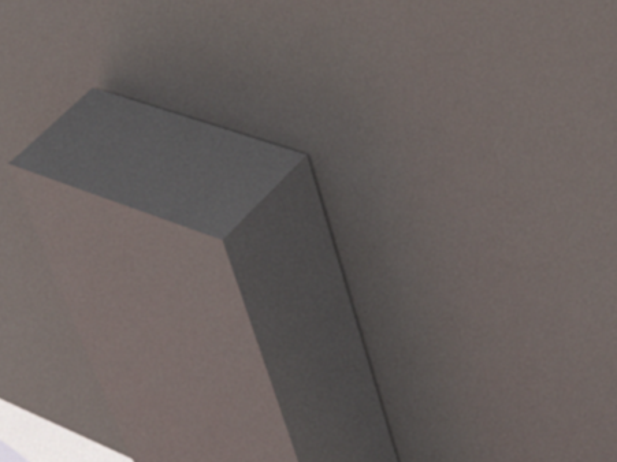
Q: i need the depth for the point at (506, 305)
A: 36.8 cm
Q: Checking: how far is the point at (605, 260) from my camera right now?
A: 34.2 cm
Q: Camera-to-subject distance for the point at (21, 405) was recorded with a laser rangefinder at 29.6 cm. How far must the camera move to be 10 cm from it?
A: 19.6 cm
